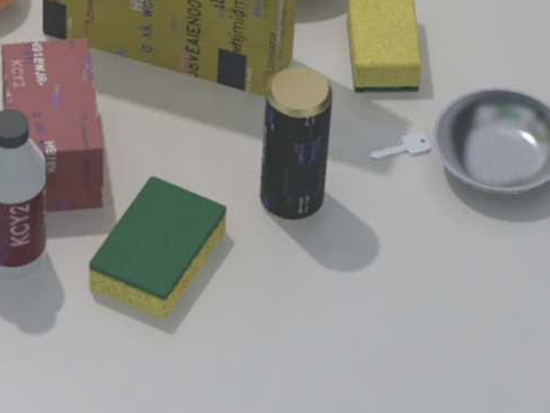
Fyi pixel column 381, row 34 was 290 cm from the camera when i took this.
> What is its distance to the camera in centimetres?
The camera is 290 cm from pixel column 381, row 34.
